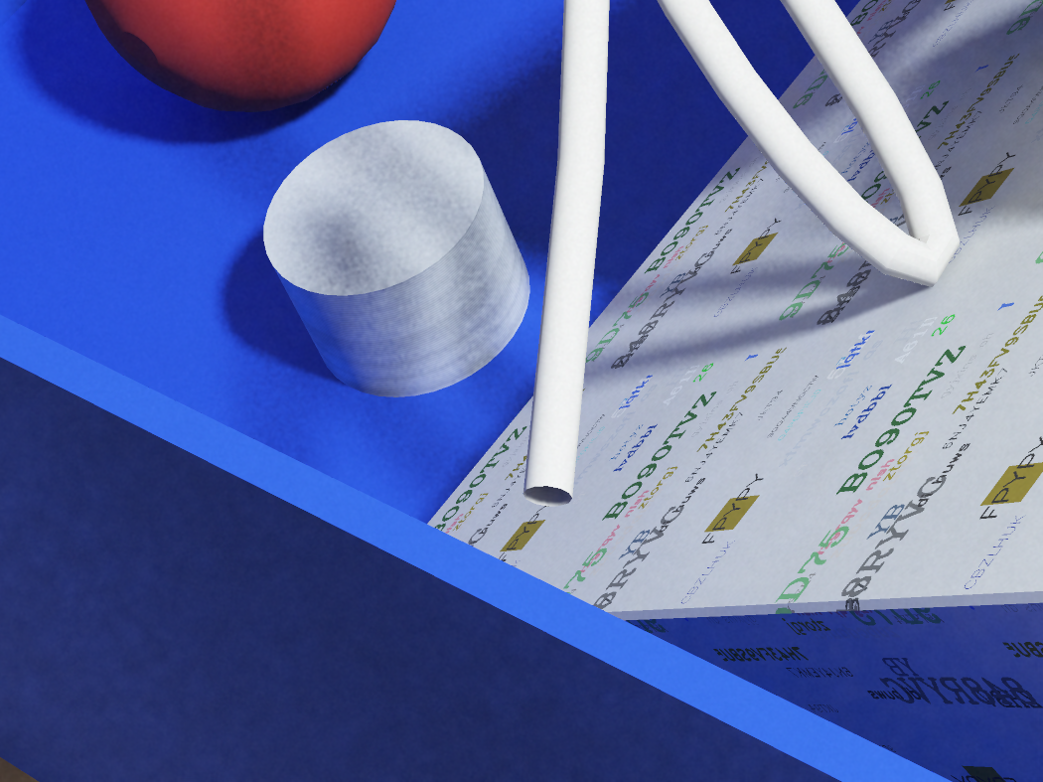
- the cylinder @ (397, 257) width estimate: 4 cm
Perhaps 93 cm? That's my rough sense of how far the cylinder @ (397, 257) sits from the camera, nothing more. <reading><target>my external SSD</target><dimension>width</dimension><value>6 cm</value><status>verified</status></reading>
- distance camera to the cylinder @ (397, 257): 51 cm
